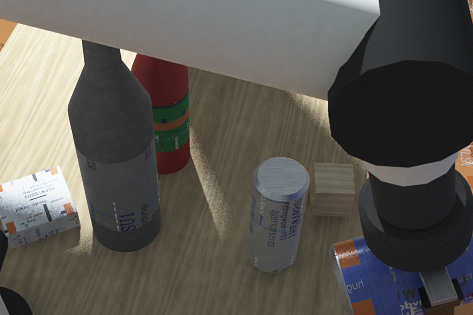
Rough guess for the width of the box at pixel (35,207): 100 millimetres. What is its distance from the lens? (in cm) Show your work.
Physical size: about 7.8 cm
Edge pixels: (0, 218), (70, 195)
Apparent size = sqrt((70 - 0)^2 + (218 - 195)^2) = 74 px
Focal length: about 710 px
Distance = focal length * physical size / apparent size = 710 * 7.8 / 74 = 74.8 cm
